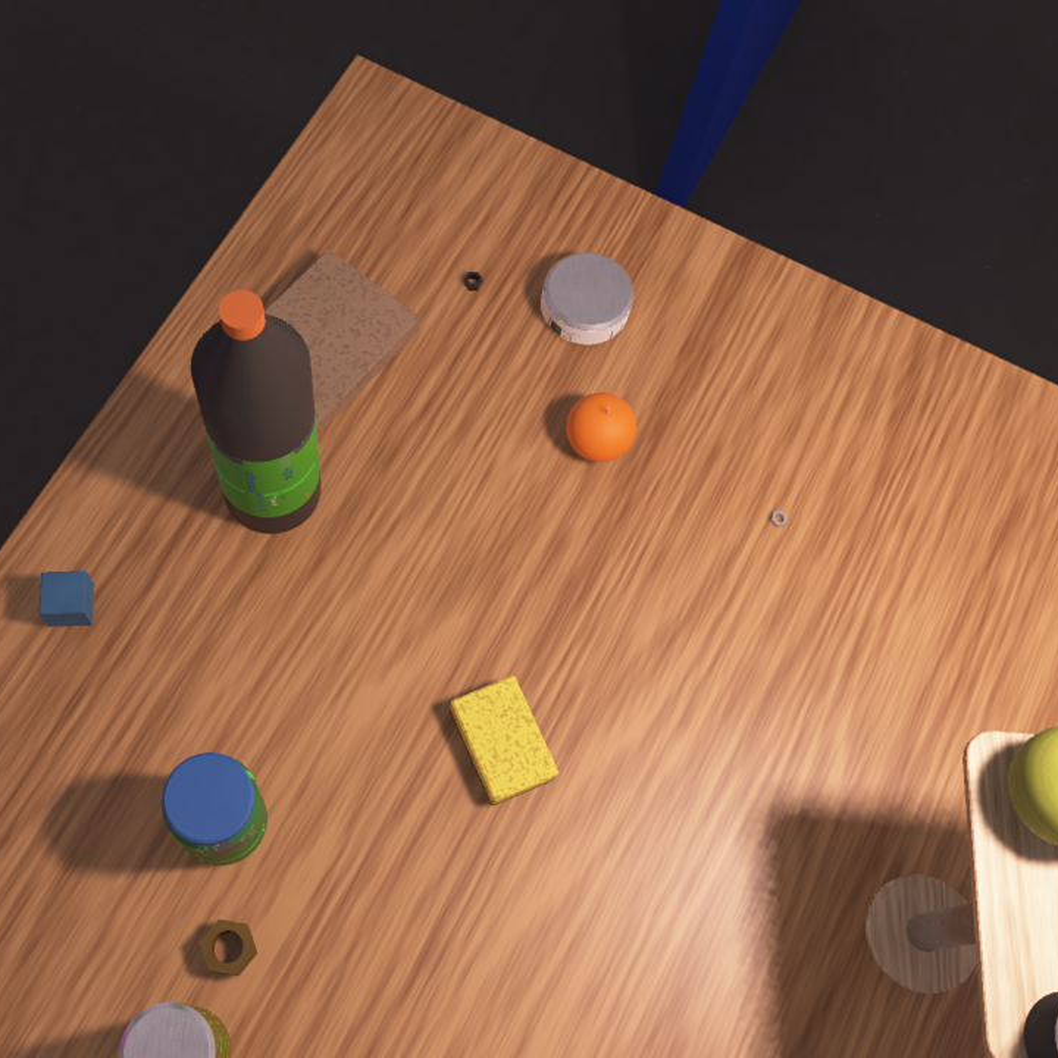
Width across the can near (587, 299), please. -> 8.4 centimeters
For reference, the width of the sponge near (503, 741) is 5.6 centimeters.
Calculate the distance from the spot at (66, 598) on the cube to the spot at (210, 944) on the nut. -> I get 28.7 centimeters.
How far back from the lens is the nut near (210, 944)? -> The depth is 95.9 centimeters.
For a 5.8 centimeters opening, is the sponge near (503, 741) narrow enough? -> yes
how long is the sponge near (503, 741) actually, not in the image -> It's 8.7 centimeters long.
